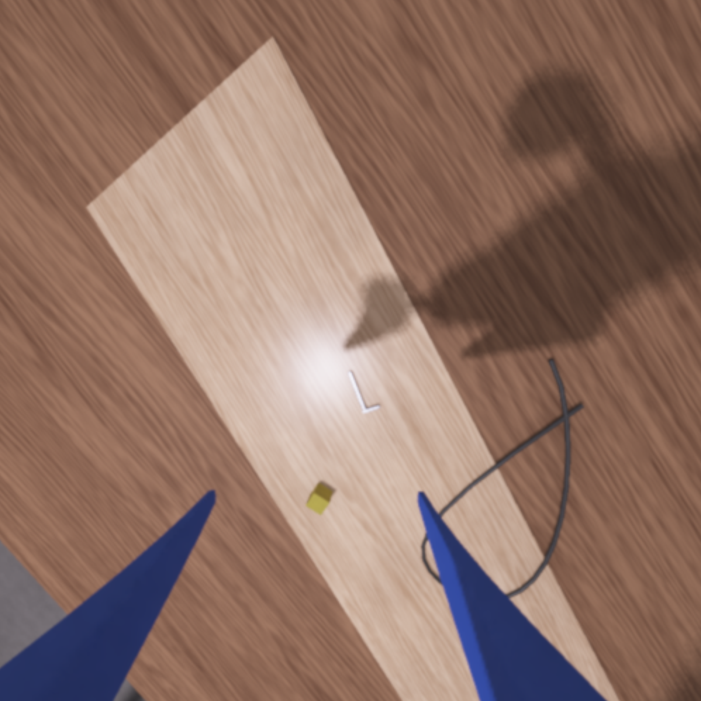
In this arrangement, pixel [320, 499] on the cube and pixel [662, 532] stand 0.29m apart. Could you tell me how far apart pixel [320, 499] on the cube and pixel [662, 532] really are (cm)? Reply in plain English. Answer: Between pixel [320, 499] on the cube and pixel [662, 532], the distance is 29 cm.
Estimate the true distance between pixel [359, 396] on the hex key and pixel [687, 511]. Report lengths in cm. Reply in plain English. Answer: Measured in 3D, the distance from pixel [359, 396] on the hex key to pixel [687, 511] is 28.2 cm.
